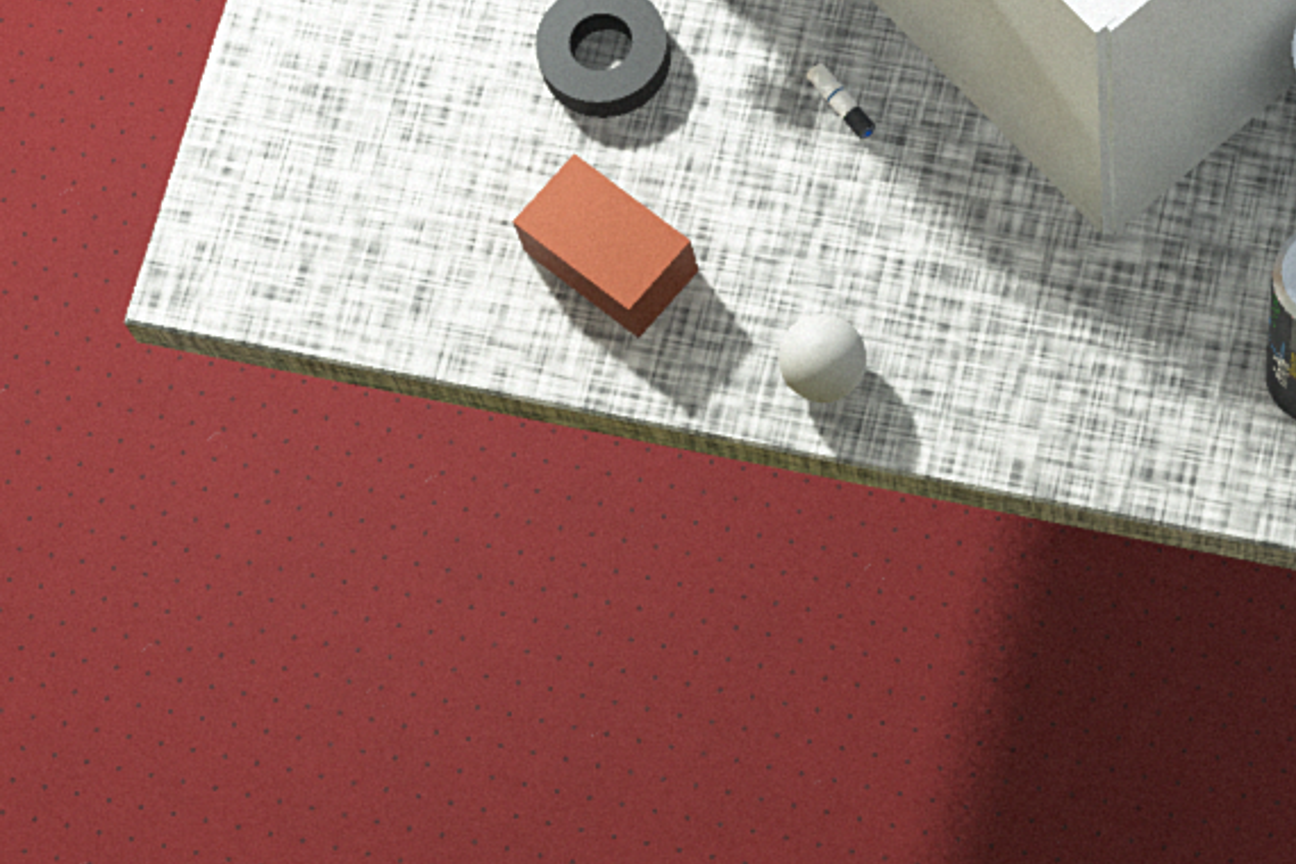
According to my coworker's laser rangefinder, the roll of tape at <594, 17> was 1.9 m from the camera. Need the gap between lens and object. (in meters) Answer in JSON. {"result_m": 1.9}
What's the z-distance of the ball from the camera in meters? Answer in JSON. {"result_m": 1.81}
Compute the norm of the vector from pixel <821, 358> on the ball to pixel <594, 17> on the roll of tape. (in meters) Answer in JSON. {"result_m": 0.23}
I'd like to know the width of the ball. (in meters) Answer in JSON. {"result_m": 0.04}
